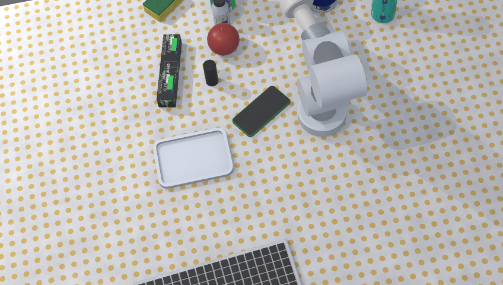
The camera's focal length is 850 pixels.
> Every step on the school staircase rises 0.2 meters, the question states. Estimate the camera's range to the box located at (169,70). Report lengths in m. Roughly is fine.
Approximately 2.1 meters.
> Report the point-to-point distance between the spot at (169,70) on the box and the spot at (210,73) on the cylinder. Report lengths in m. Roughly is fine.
Approximately 0.1 meters.
